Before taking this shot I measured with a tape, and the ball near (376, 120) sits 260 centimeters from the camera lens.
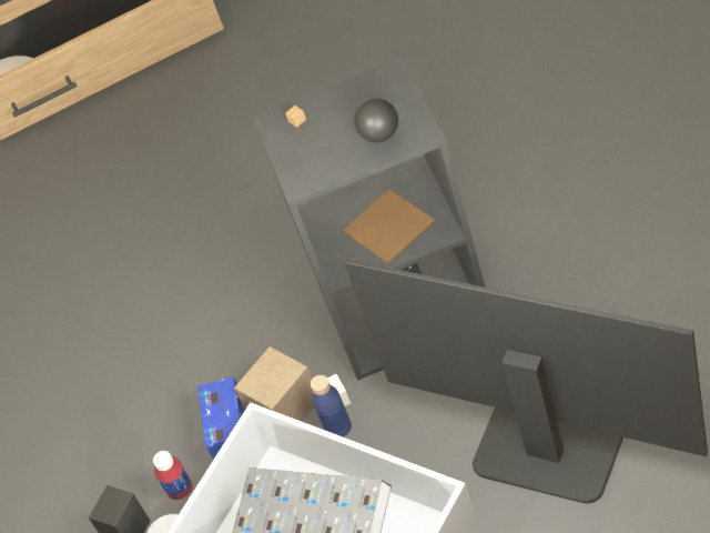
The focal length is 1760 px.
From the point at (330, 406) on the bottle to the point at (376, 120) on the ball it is 52 centimeters.
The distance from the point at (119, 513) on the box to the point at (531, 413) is 68 centimeters.
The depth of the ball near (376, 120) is 260 centimeters.
